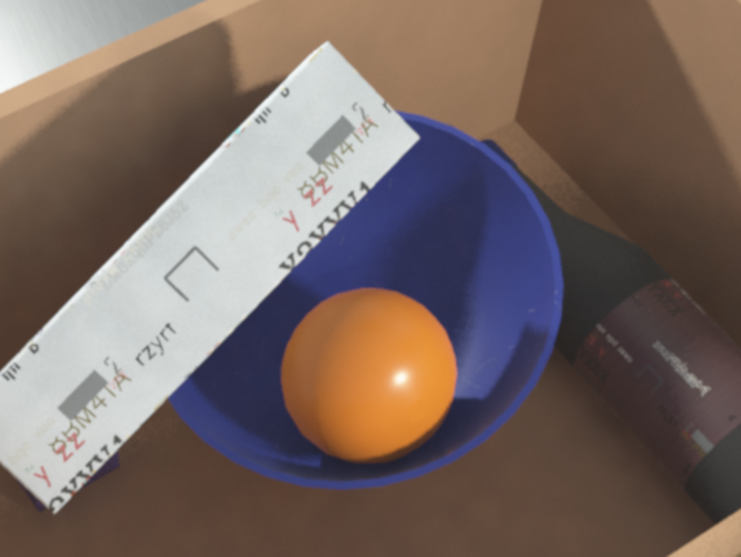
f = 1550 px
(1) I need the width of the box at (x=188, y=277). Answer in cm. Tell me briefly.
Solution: Looks like 4.9 centimeters.
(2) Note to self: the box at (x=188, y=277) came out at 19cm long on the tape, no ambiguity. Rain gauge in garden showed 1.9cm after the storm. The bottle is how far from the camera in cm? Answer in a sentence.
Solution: That's 66.9 centimeters.
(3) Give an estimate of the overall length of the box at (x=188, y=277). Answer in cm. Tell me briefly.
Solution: 19 centimeters end to end.
